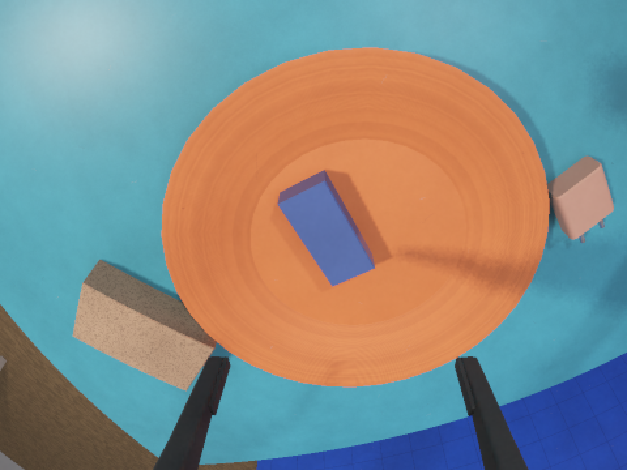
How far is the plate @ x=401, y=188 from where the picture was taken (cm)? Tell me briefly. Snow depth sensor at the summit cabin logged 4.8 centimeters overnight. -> 21.4 centimeters.
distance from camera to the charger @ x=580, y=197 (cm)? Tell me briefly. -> Roughly 19.7 centimeters from the viewpoint.
